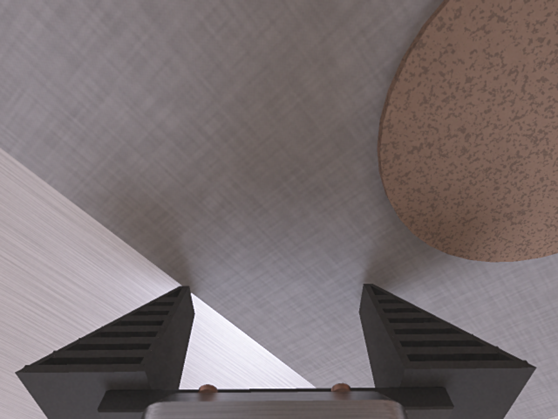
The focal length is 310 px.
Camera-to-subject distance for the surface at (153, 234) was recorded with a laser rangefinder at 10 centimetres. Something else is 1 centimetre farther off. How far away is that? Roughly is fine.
11 centimetres
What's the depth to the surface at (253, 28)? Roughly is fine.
7 centimetres
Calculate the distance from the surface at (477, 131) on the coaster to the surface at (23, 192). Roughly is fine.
13 centimetres
